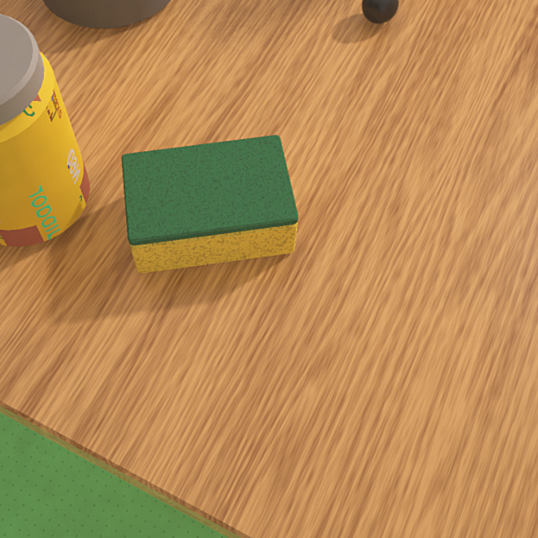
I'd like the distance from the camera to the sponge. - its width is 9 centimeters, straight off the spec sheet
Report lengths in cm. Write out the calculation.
Actual size ≈ 9.0 cm (from the question)
Opposite edges: (126, 214), (293, 193)
Size in pixels = √((293 − 126)² + (214 − 193)²) = 168 px
Focal length ≈ 680 px
Depth = focal length × actual size / size in pixels = 680 × 9.0 / 168 = 36.4 cm
